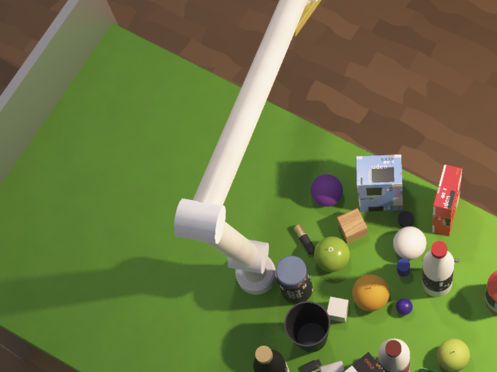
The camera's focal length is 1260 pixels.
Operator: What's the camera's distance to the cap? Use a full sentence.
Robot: The depth at the cap is 2.57m.
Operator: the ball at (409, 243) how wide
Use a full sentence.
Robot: Edge to edge, the ball at (409, 243) spans 0.06m.
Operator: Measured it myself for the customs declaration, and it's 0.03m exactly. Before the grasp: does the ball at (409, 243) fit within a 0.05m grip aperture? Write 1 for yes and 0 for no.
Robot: 1
